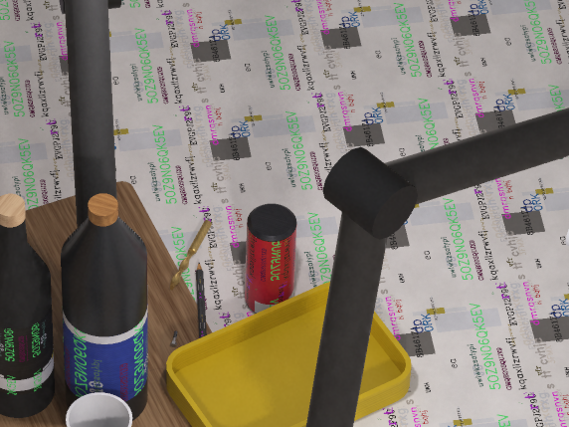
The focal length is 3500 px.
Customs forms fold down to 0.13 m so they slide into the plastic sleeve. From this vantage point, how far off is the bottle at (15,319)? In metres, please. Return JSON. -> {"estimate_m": 3.58}
